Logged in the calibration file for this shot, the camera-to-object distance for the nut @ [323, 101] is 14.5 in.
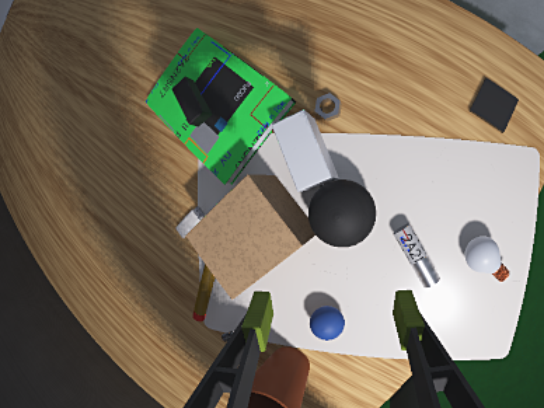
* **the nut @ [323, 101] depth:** 14.5 in
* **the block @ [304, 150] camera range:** 13 in
